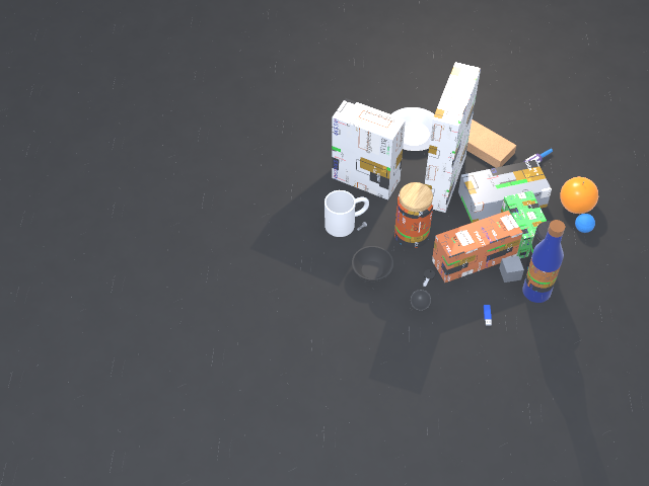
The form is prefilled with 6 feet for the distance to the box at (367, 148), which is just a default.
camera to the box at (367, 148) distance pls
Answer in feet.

approx. 6.9 feet

